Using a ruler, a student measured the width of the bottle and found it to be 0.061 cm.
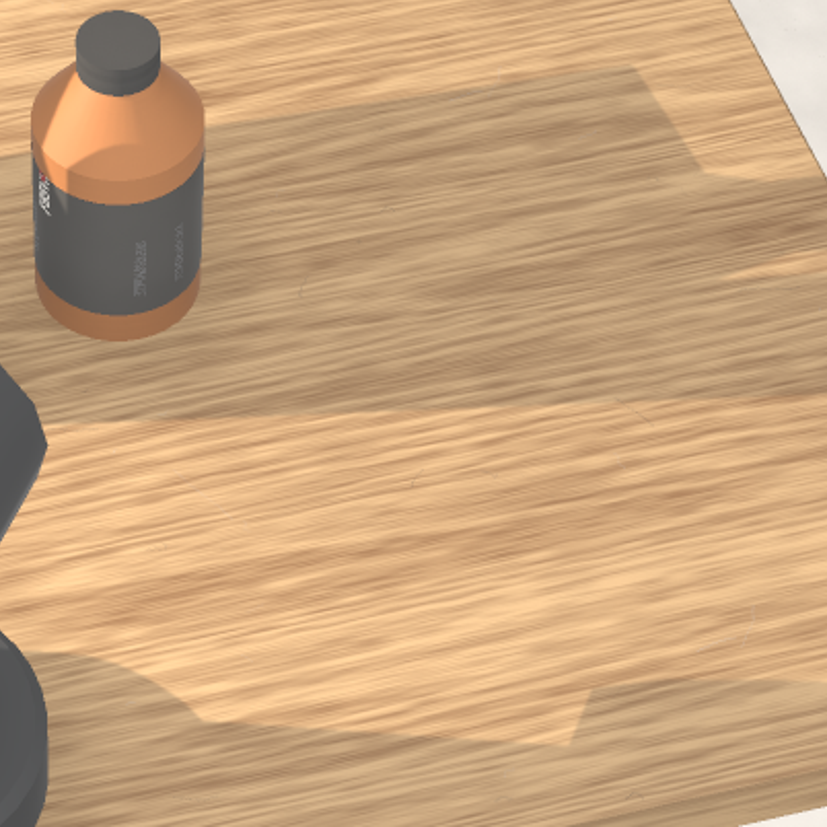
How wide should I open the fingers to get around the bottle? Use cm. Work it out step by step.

0.061 cm can't be right, so I'll go by the picture.
Depth: about 118.6 cm
Endpoints: (33, 175), (202, 175)
Apparent span = 202 - 33 = 169 px
Focal length: about 3280 px
Real span = depth * apparent span / focal length = 118.6 * 169 / 3280 = 6.1 cm
